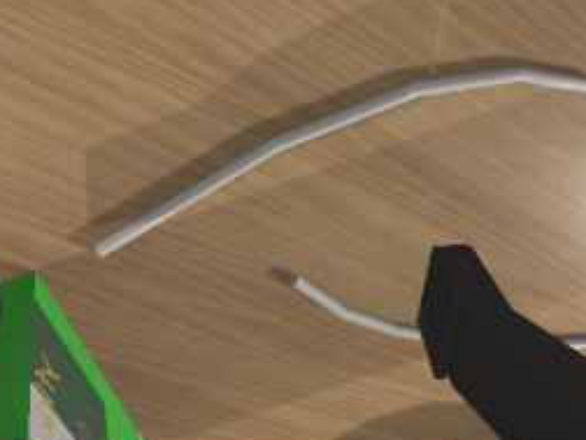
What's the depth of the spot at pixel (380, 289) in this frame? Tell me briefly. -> It's about 0.213 metres away.
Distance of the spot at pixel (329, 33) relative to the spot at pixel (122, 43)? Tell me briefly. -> Approximately 0.051 metres.
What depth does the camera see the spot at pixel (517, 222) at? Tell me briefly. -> Somewhere near 0.216 metres.
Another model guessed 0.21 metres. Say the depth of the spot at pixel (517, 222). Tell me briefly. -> Roughly 0.216 metres from the viewpoint.
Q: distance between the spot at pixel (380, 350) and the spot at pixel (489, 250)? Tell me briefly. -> Close to 0.05 metres.
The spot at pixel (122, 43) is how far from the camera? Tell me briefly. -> Maybe 0.147 metres.
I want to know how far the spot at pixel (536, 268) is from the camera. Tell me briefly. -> Roughly 0.23 metres.
